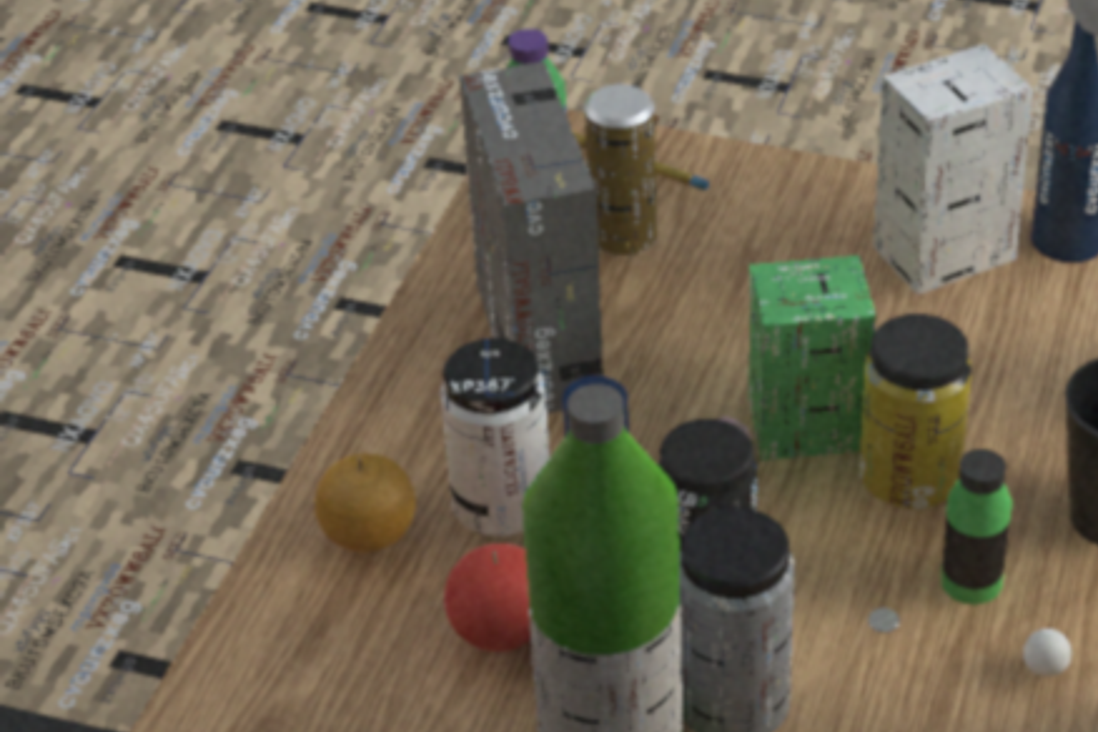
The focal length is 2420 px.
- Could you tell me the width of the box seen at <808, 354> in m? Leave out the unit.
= 0.08
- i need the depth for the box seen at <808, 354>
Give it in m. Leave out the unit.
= 1.67
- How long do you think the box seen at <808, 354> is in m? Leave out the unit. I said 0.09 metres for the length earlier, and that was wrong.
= 0.14
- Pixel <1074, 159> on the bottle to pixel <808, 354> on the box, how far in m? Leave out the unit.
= 0.3
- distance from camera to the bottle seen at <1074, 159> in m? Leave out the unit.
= 1.84
